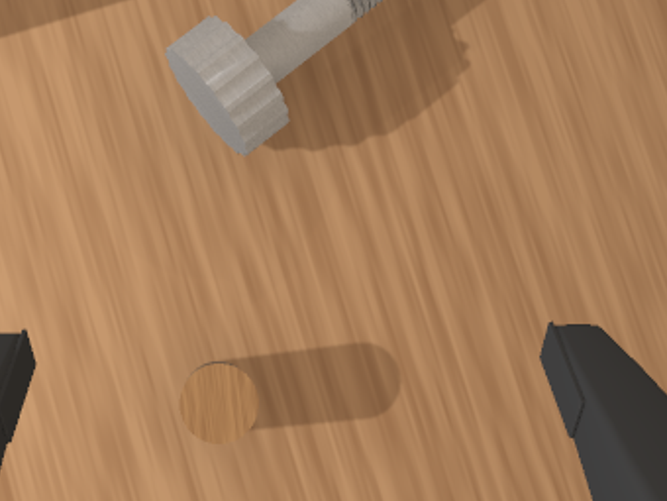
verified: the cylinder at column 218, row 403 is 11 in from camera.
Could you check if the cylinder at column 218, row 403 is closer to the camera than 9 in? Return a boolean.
False
